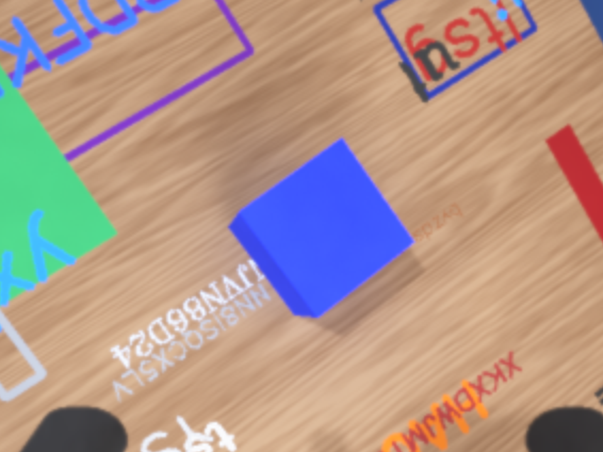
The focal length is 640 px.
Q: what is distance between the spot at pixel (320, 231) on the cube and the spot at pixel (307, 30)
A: approx. 10.4 centimeters
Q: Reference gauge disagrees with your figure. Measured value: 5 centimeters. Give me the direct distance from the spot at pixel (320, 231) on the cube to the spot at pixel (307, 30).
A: 5 centimeters
